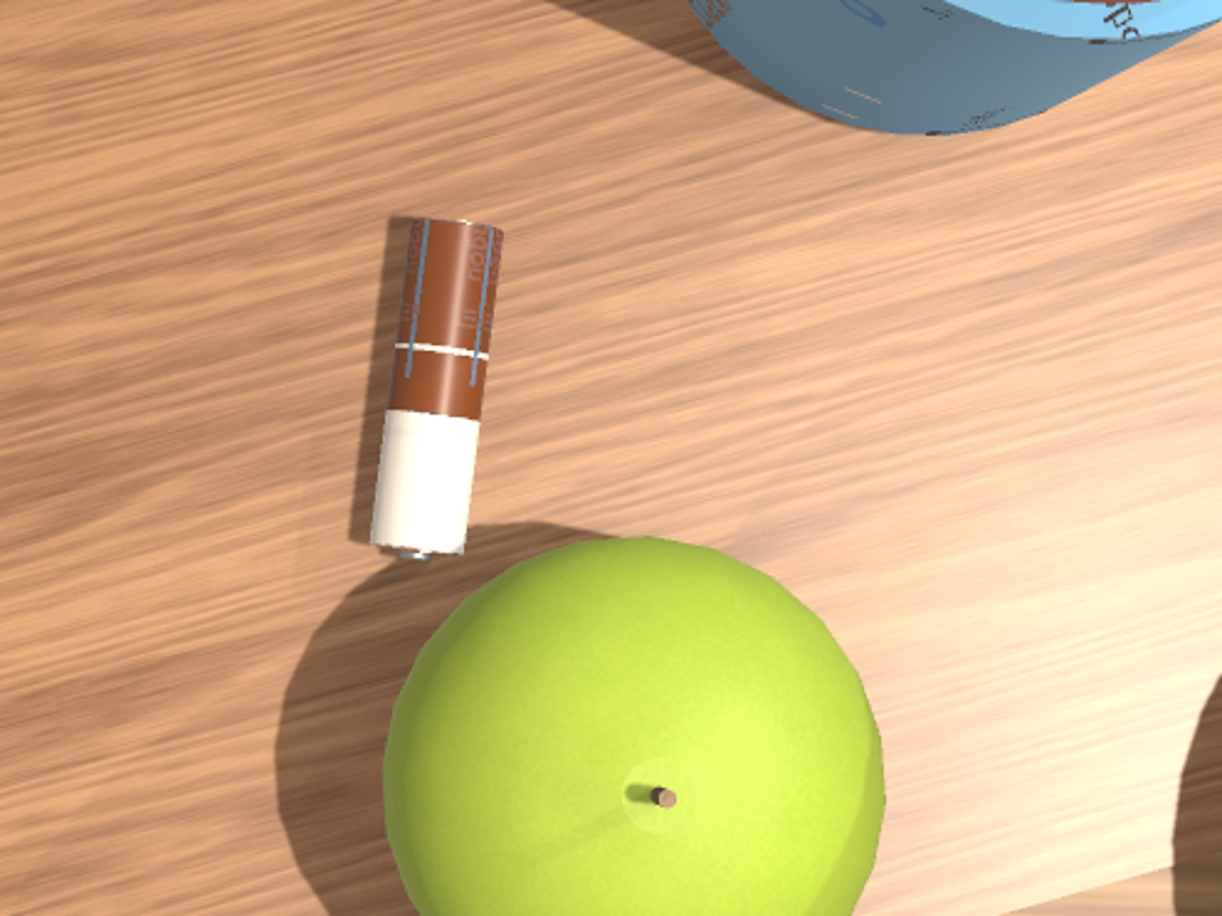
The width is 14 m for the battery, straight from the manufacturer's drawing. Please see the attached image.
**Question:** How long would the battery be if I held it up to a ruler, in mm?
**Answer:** 51 millimeters, roughly.

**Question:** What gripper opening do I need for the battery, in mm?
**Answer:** About 14 millimeters, going by the photo. Is 14 m a typo?

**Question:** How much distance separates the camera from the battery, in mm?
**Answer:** Depth: 699 millimeters.

